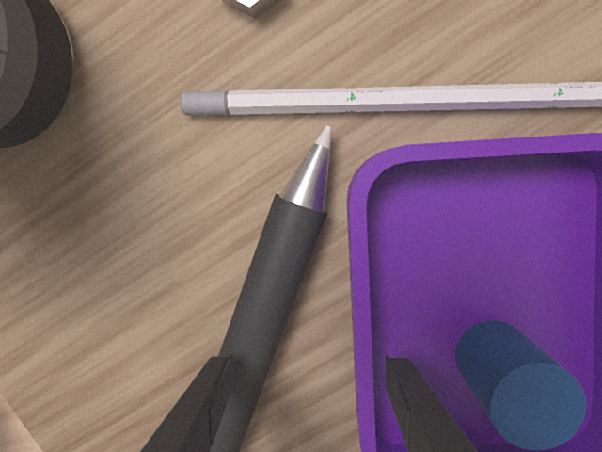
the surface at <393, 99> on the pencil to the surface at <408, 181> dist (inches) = 1
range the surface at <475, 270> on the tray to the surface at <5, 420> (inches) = 7
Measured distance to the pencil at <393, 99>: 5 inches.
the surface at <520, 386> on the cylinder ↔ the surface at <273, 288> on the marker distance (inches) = 3
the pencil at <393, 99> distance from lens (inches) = 5
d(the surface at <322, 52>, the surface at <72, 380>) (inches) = 6
